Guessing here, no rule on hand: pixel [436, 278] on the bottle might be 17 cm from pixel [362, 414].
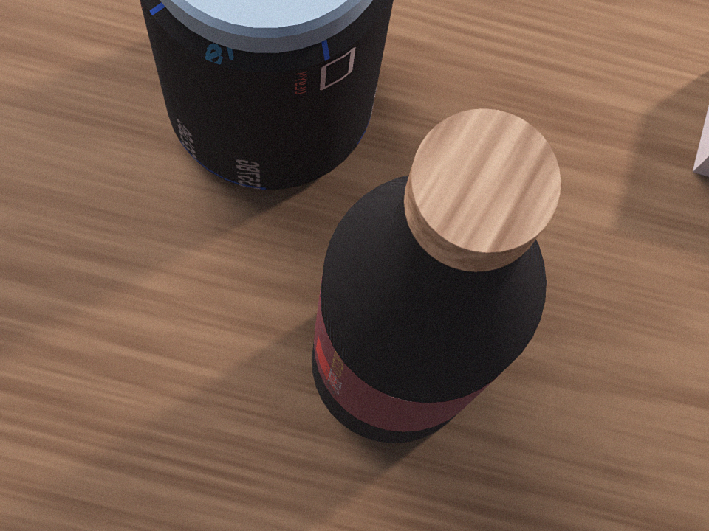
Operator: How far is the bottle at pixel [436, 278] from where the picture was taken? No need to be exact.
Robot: Close to 30 cm.
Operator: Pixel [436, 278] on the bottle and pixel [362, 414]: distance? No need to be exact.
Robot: Looks like 14 cm.
